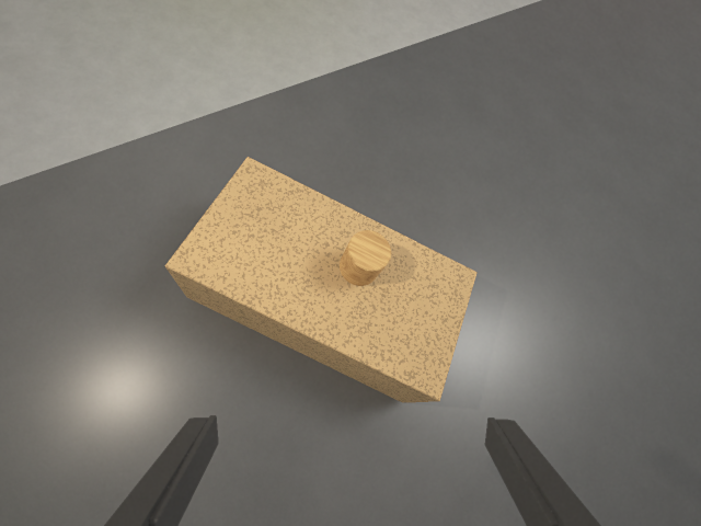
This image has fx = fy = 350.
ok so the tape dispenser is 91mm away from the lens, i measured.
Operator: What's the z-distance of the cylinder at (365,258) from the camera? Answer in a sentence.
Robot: The camera is 274mm from the cylinder at (365,258).
